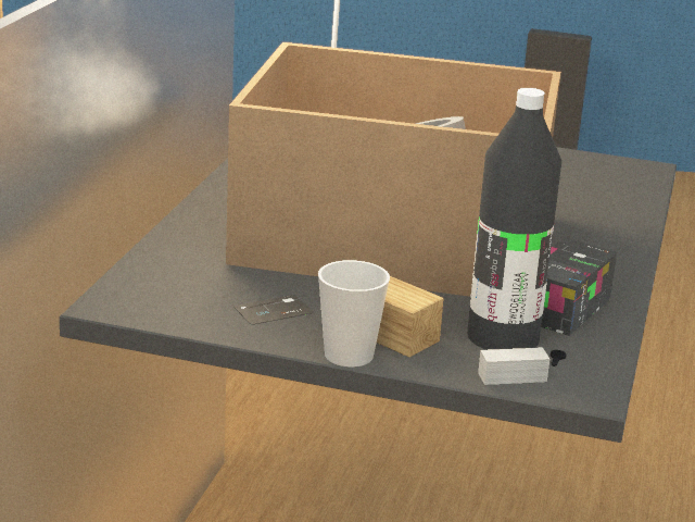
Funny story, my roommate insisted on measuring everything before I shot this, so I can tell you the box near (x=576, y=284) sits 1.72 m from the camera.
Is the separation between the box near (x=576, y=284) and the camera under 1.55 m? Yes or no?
No

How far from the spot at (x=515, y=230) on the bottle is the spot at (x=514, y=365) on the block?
0.15 m

